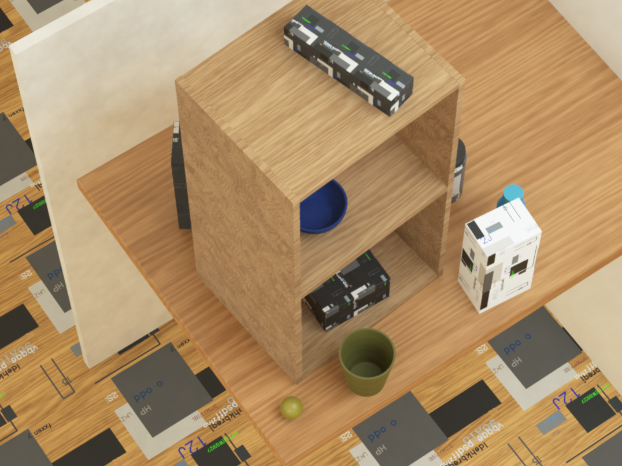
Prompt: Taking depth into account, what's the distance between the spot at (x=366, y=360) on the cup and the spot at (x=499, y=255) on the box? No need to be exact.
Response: approximately 0.3 m

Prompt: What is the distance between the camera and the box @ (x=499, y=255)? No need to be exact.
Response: approximately 2.9 m

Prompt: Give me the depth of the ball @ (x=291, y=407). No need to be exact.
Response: approximately 2.9 m

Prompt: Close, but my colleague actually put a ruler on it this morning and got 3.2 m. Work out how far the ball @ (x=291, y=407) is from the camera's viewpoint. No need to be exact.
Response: 3.2 m

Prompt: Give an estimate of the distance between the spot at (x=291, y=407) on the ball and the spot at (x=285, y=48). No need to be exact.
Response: approximately 0.6 m

